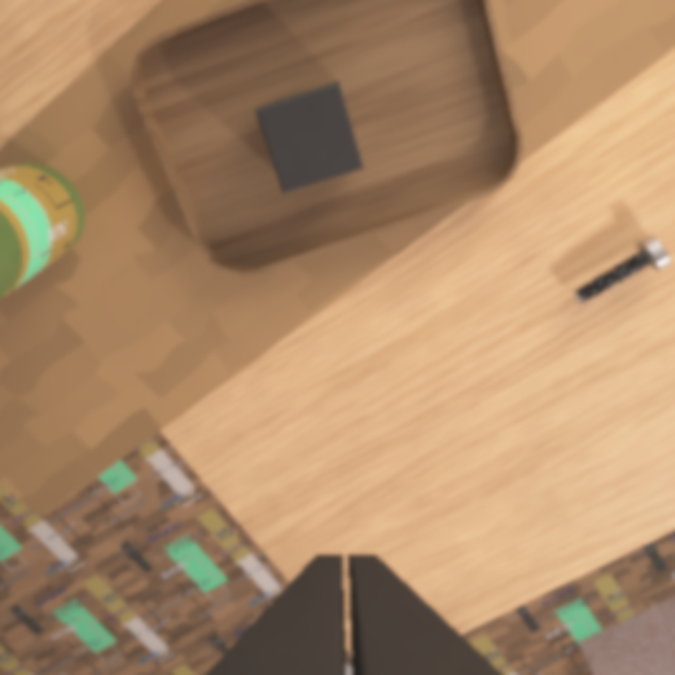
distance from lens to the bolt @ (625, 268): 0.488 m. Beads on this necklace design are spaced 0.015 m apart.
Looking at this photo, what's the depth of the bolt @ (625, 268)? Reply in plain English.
Depth: 0.488 m.
